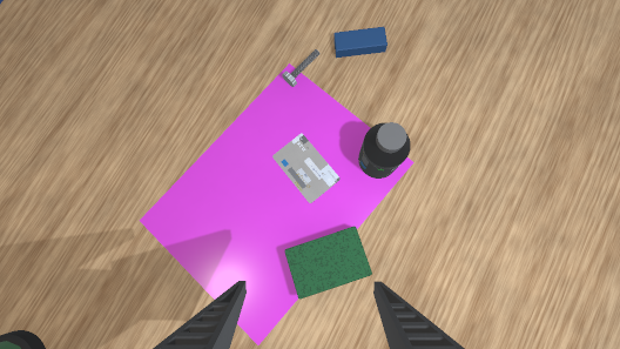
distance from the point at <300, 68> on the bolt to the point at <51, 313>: 47cm
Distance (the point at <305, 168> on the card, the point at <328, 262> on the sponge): 12.9cm
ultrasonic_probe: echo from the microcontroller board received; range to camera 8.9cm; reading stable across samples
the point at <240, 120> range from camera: 46.1cm
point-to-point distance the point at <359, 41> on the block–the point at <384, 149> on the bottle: 19.8cm
